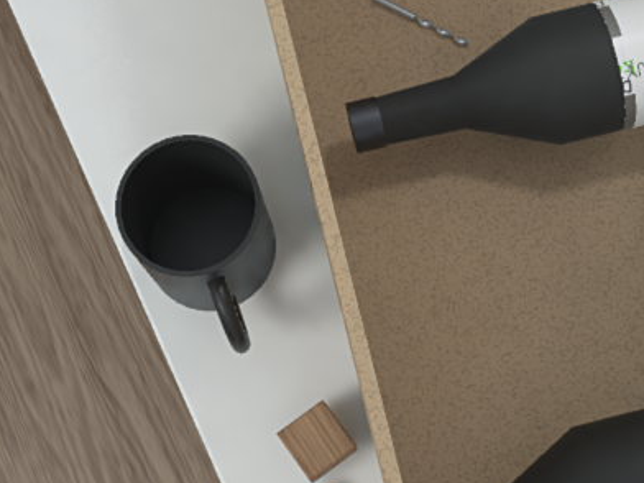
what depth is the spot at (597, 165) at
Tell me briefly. Close to 37.3 in.
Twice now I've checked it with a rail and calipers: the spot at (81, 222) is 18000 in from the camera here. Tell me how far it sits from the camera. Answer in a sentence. That 18000 in doesn't fit this picture. I'd estimate 70.9 in.
